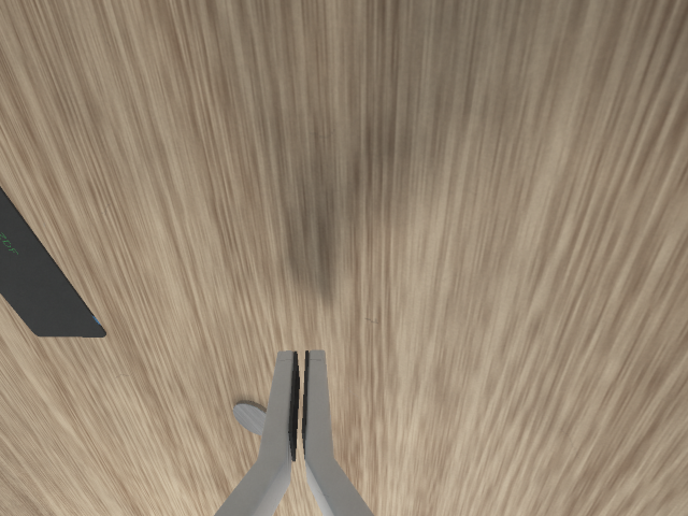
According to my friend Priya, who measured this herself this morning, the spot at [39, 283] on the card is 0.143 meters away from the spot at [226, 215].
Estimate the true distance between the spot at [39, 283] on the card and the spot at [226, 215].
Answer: 0.143 meters.
